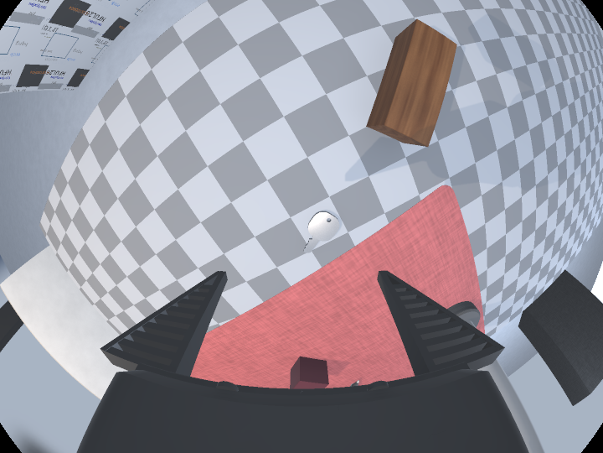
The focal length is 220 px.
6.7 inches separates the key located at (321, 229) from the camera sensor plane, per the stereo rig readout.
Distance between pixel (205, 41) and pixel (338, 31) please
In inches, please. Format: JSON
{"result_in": 3.8}
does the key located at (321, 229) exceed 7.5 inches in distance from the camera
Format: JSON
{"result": false}
